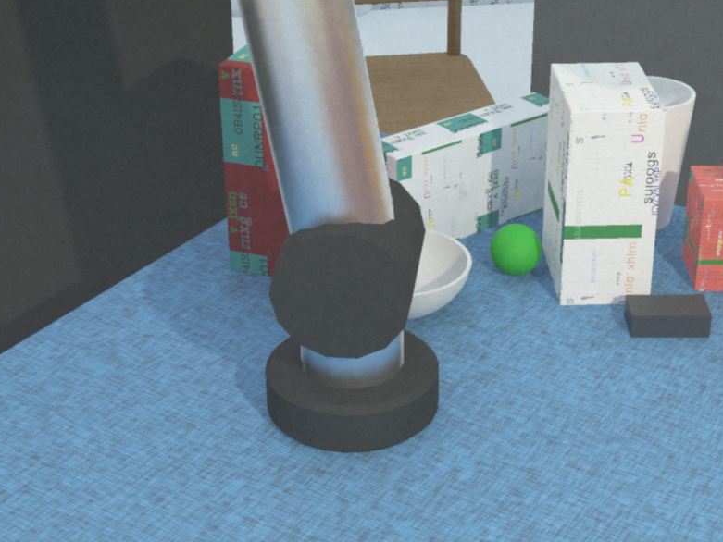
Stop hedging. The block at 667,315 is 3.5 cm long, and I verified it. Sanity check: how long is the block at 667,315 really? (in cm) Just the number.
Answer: 3.5
